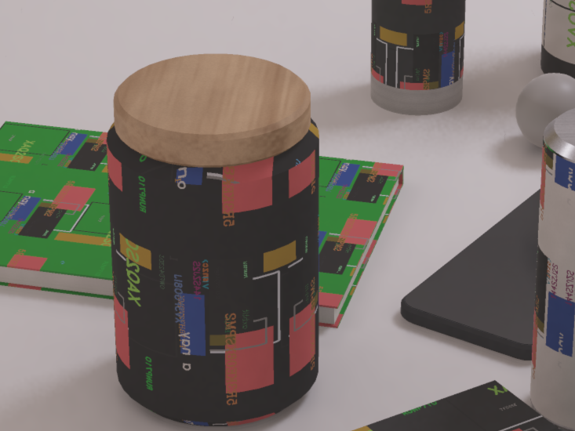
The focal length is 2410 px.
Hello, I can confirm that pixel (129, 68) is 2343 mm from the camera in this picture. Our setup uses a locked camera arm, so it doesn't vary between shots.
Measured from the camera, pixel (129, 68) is 2343 mm away.
